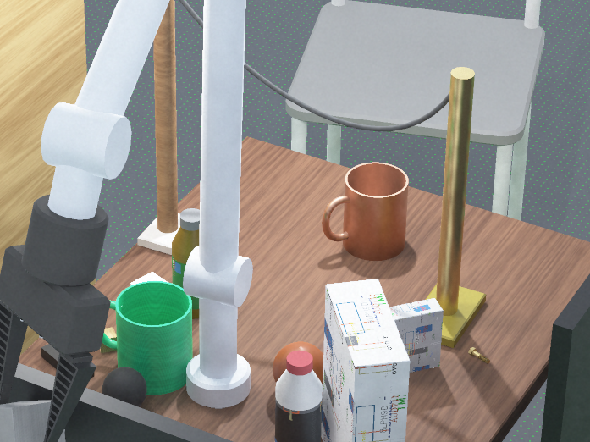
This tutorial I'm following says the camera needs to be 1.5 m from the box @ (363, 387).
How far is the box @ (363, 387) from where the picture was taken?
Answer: 2.47 m
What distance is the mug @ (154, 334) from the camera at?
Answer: 2.71 m
